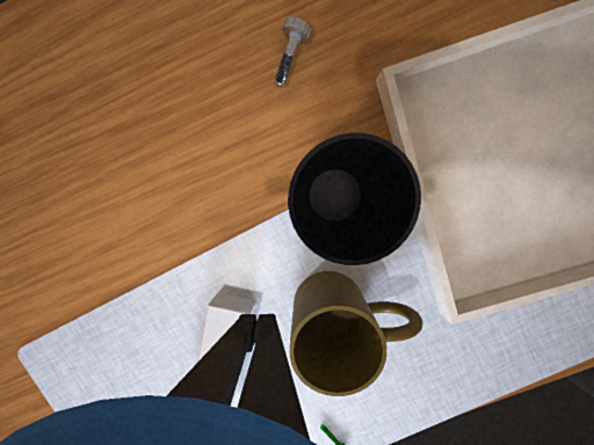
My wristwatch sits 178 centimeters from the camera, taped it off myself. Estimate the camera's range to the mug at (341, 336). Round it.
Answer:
Around 27 centimeters.
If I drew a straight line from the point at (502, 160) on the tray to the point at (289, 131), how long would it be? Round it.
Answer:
Around 19 centimeters.
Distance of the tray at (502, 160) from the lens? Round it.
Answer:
Roughly 25 centimeters from the viewpoint.
